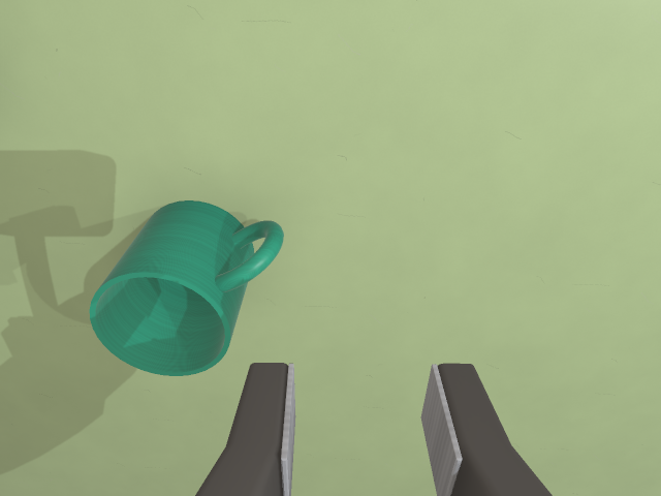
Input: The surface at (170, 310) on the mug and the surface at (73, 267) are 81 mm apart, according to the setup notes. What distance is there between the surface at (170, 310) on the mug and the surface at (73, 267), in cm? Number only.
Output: 8.1
